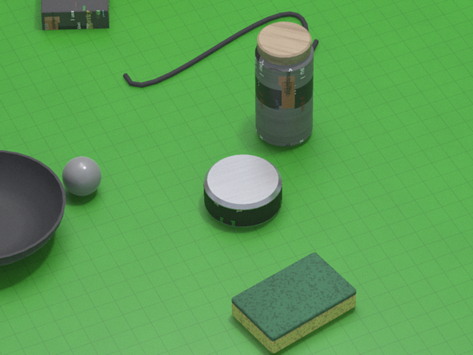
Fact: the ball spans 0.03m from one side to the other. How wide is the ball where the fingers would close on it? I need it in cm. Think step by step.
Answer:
True size = 3.0 cm (from the question)
There's nothing to calculate: the width is 3.0 cm.
